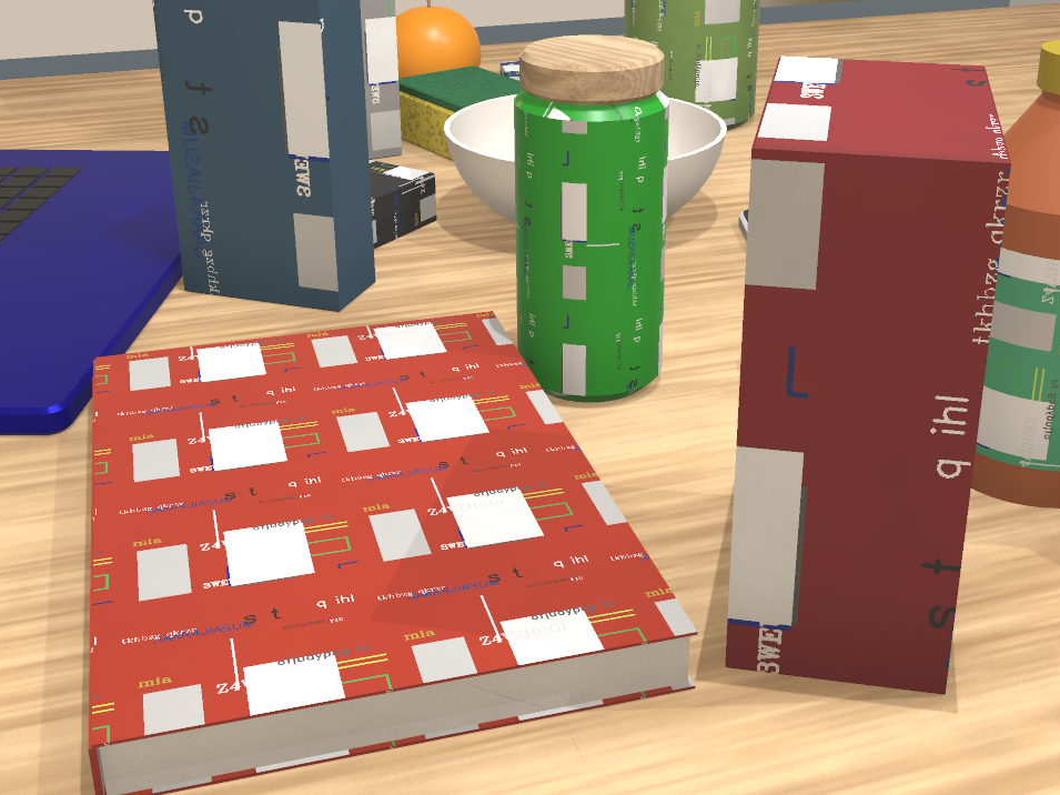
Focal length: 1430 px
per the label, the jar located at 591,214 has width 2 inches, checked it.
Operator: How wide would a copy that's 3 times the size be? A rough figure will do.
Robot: 6 inches
